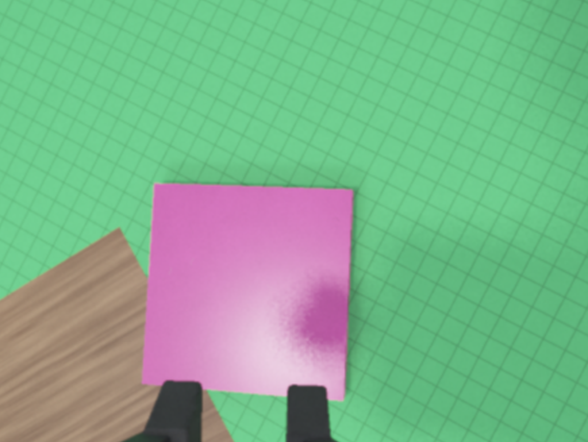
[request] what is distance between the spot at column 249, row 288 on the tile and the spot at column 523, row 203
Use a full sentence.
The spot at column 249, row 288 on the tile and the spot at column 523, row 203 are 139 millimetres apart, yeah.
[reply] The 3D distance between the spot at column 249, row 288 on the tile and the spot at column 523, row 203 comes to 139 millimetres.
